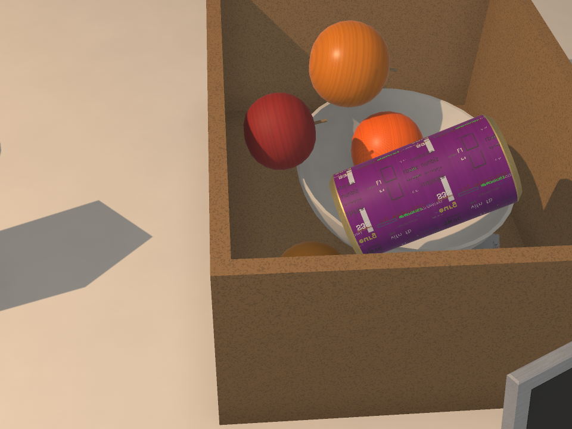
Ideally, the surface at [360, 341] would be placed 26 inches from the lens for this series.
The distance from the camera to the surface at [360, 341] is 19.8 inches.
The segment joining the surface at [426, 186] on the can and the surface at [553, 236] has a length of 7.5 inches.
